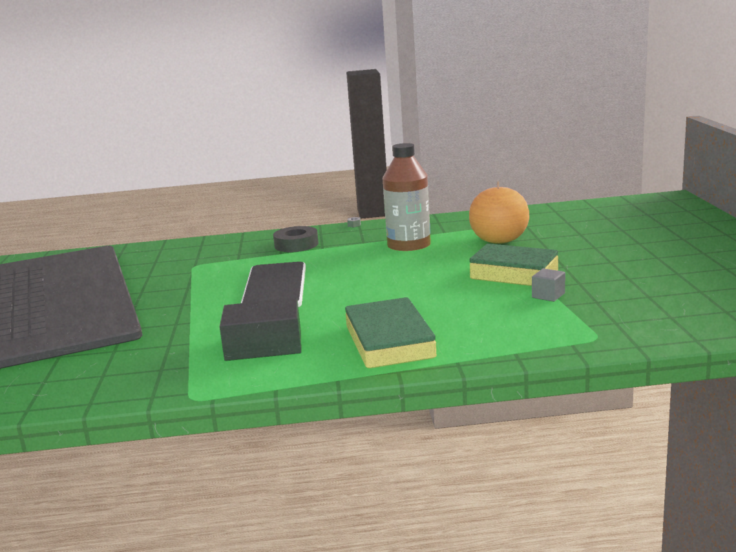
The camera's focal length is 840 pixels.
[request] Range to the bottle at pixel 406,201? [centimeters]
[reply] 113.6 centimetres or so.
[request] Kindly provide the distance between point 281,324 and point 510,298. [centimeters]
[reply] Close to 27.8 centimetres.
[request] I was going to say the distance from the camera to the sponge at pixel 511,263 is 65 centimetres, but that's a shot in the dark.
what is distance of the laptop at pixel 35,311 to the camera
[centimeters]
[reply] Approximately 101.3 centimetres.
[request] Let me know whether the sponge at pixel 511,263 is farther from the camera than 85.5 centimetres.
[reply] Yep
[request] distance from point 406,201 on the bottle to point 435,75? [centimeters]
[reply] Somewhere around 105.4 centimetres.
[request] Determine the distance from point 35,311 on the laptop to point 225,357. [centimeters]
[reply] approx 29.4 centimetres
